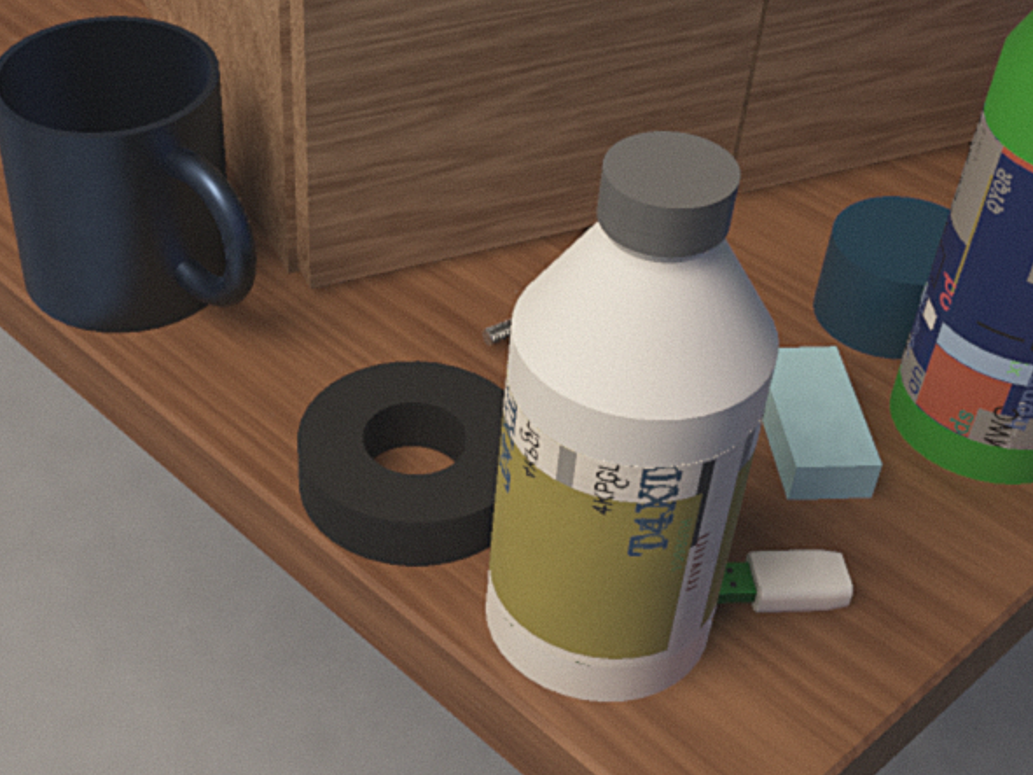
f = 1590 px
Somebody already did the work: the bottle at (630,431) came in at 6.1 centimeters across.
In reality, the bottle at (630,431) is 6.1 centimeters wide.
